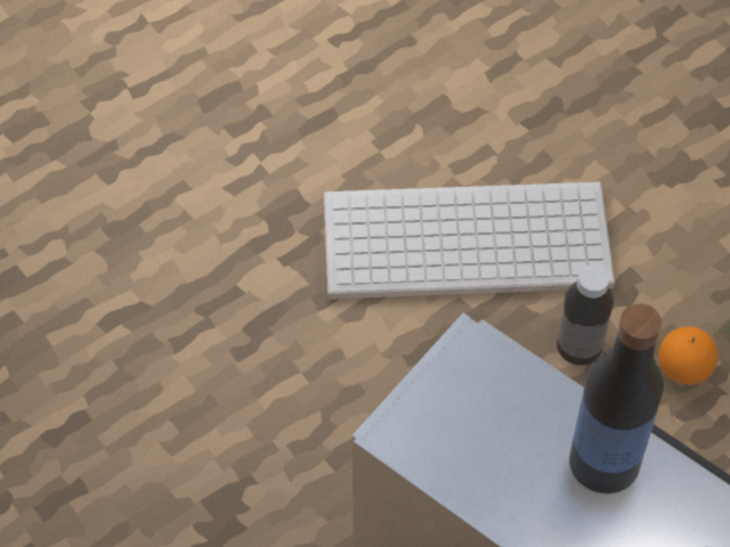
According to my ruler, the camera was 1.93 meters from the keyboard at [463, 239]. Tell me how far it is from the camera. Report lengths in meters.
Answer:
1.93 meters
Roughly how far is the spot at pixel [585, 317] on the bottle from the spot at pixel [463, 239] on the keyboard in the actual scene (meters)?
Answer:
0.2 meters
